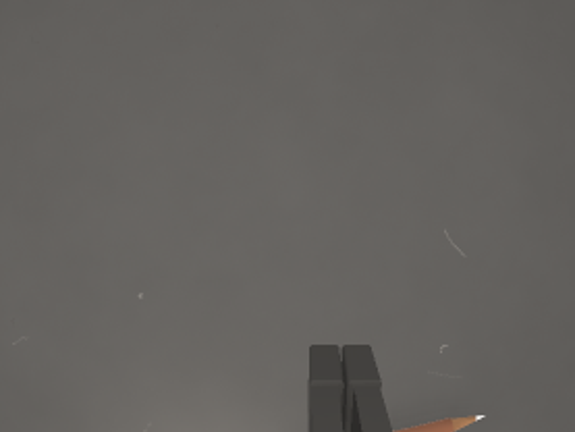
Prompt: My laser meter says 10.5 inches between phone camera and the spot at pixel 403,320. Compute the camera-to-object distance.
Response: 10.5 inches

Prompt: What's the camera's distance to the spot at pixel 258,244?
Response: ~10.2 inches

